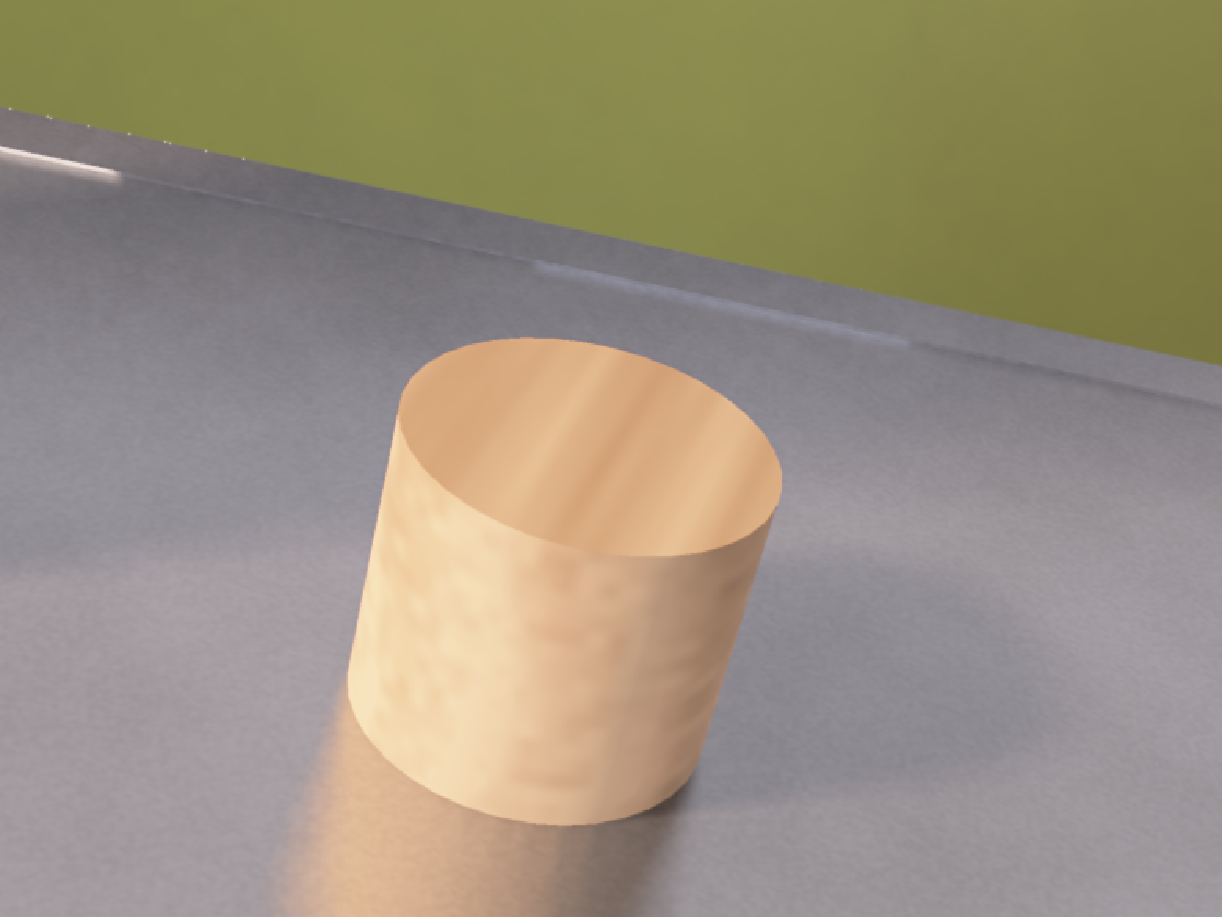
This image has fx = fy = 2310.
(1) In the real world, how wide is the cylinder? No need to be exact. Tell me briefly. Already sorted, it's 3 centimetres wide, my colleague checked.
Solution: Based on your figure, 3 centimetres.
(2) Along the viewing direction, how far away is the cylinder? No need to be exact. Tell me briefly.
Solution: 17 centimetres.
